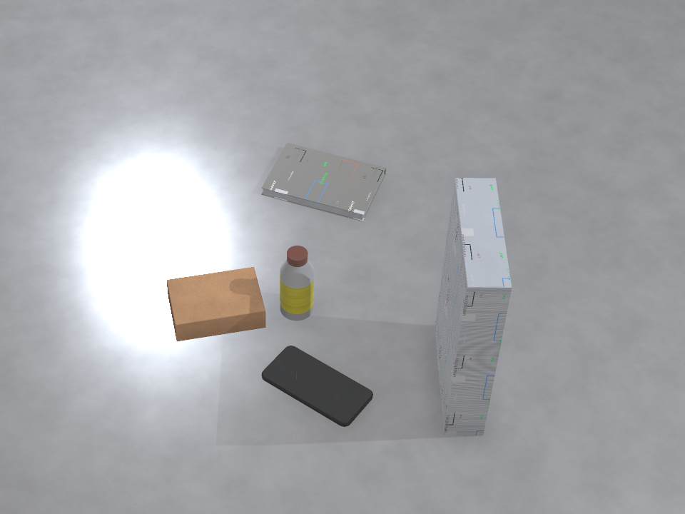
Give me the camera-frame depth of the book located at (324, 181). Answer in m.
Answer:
Somewhere near 2.06 m.
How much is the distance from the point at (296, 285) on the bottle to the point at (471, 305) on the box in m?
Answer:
My estimate is 0.35 m.
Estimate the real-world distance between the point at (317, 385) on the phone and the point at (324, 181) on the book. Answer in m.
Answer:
Somewhere around 0.41 m.
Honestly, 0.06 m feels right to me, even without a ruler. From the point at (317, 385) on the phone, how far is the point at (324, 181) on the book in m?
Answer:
I get 0.41 m.
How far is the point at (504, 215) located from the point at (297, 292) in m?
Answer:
Approximately 0.41 m.
